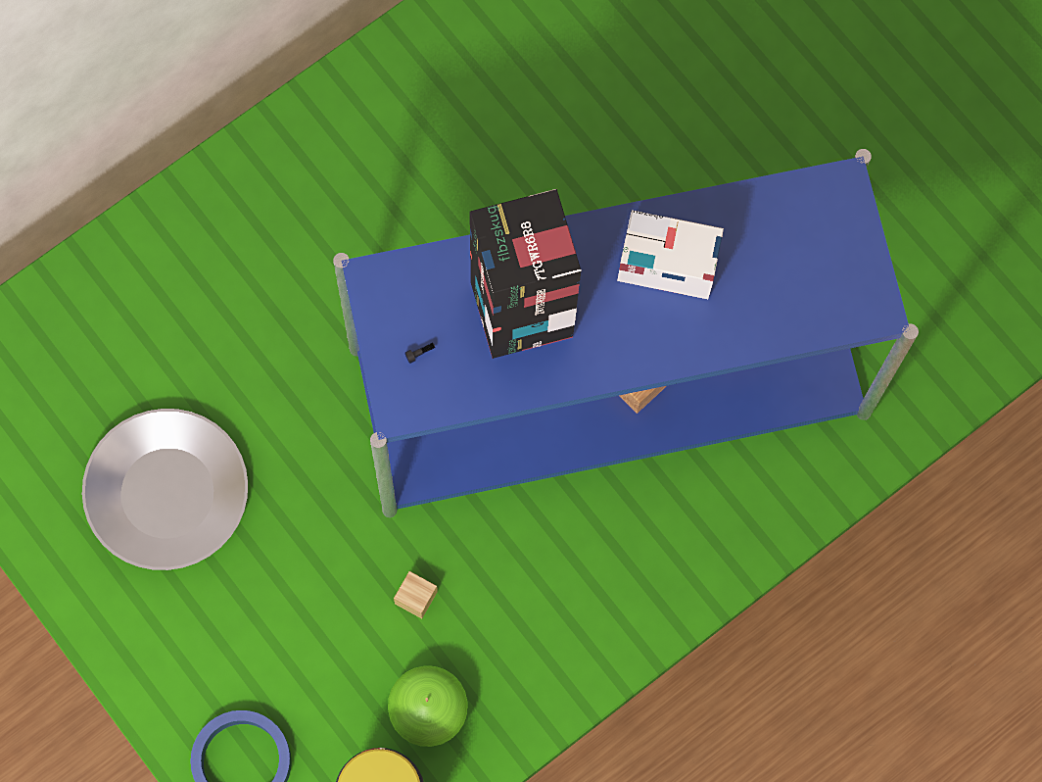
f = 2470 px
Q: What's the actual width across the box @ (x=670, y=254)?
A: Somewhere near 0.08 m.
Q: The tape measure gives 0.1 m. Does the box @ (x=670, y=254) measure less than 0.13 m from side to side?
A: yep
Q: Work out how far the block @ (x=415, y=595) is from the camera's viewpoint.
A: Depth: 2.91 m.
